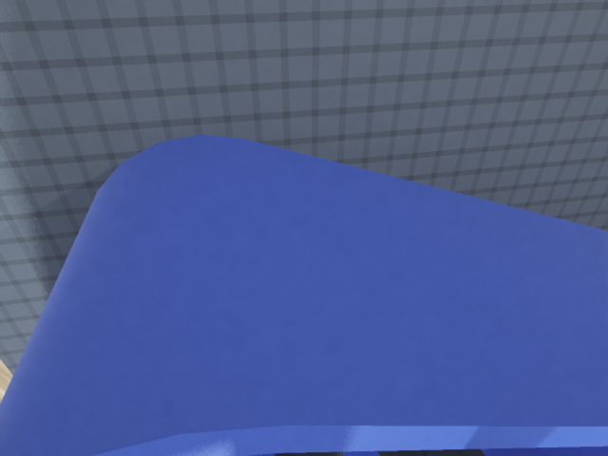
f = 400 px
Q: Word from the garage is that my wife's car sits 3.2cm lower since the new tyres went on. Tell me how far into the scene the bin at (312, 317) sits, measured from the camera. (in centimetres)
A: roughly 6.7 cm
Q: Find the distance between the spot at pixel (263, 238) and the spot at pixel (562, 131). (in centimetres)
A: roughly 12.1 cm
